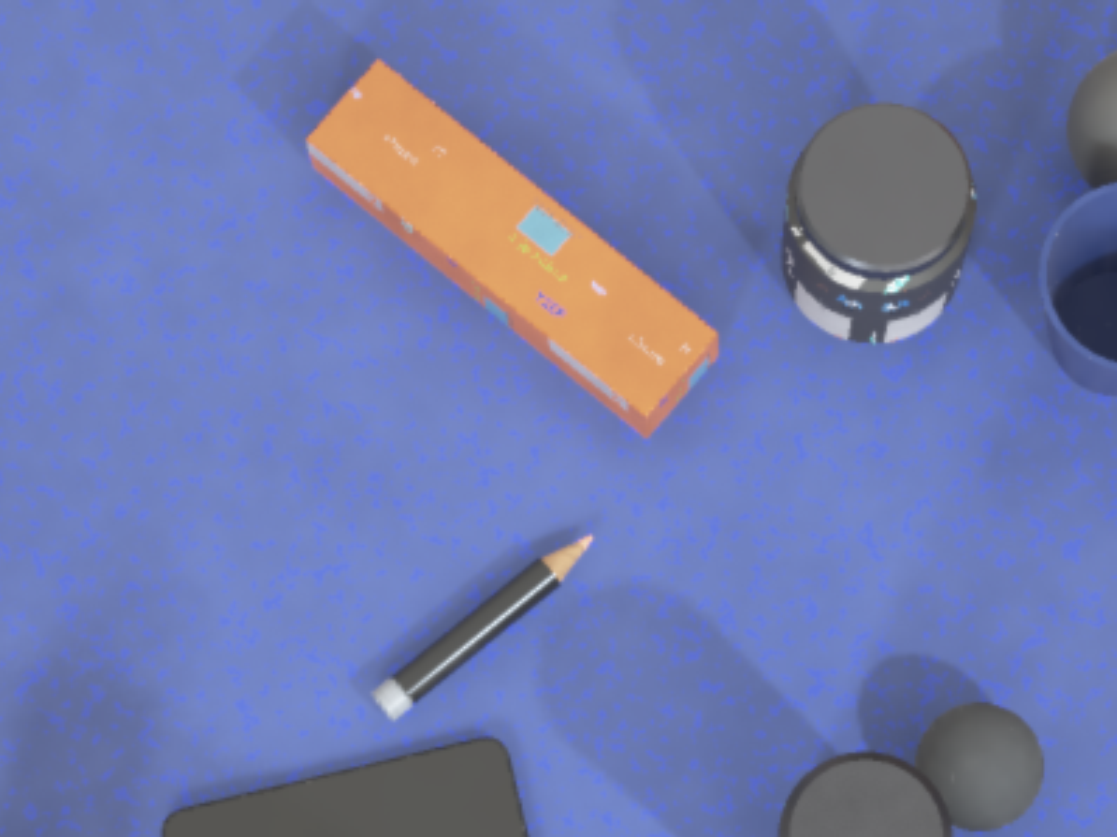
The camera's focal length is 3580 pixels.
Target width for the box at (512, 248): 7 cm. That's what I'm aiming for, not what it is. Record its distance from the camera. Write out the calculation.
Actual size ≈ 5.1 cm
Opposite edges: (472, 296), (550, 201)
Apparent size = sqrt((550 - 472)^2 + (296 - 201)^2) = 123 px
Depth = focal length * actual size / apparent size = 3580 * 5.1 / 123 = 148.4 cm
